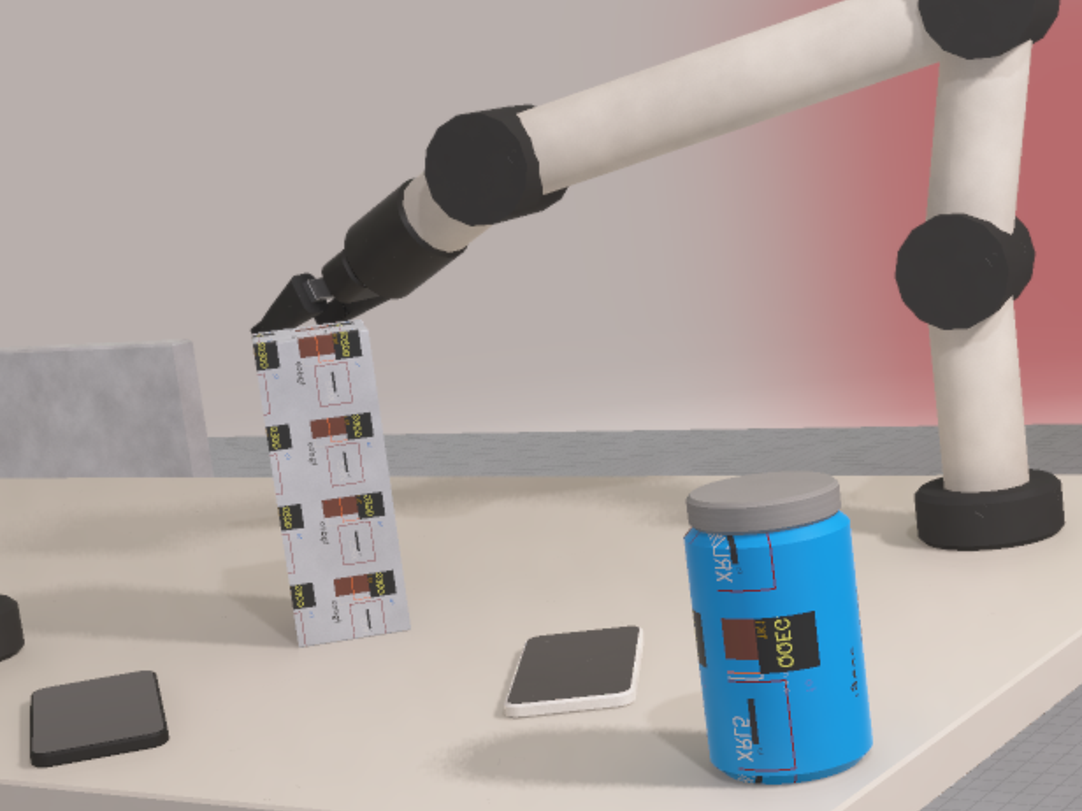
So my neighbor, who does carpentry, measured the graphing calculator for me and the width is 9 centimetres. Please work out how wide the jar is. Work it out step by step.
Distance ≈ 107.7 cm
Opposite edges: (697, 637), (859, 618)
Size in pixels = √((859 - 697)² + (637 - 618)²) = 163 px
Focal length ≈ 2330 px
True size = distance × size in pixels / focal length = 107.7 × 163 / 2330 = 7.5 cm
